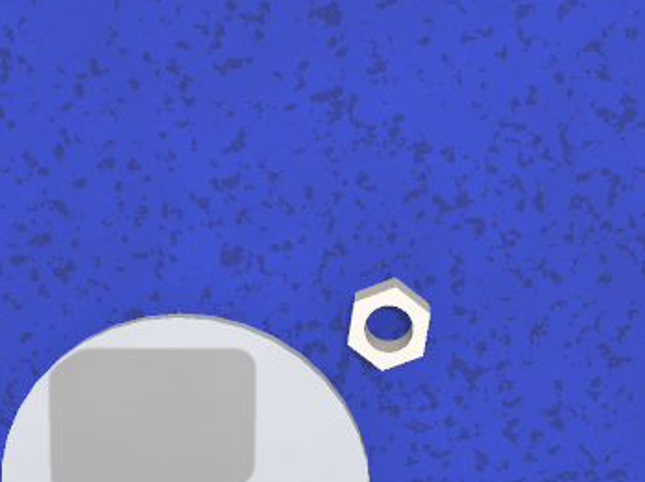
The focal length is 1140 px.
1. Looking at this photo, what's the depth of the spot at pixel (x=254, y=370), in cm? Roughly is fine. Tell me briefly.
The depth is 30 centimeters.
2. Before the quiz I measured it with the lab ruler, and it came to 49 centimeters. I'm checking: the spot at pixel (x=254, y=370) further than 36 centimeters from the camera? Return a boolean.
true
